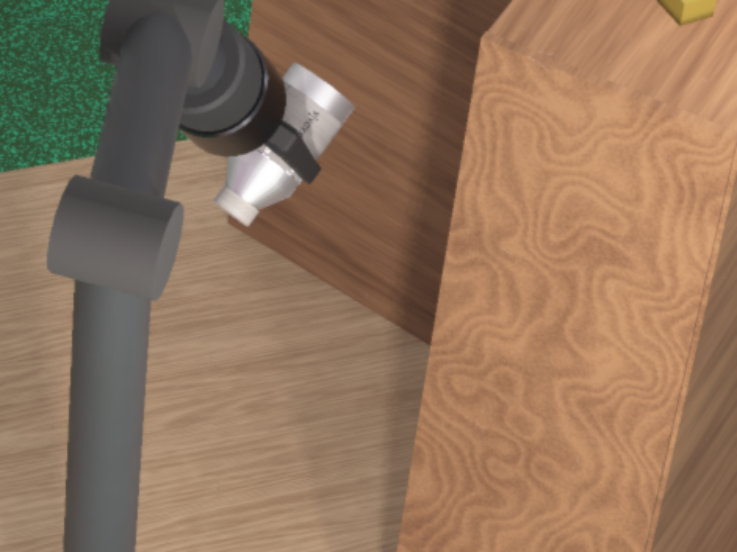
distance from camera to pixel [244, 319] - 10.7 feet
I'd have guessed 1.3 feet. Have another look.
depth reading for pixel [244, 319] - 10.7 feet
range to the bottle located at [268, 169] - 9.2 feet
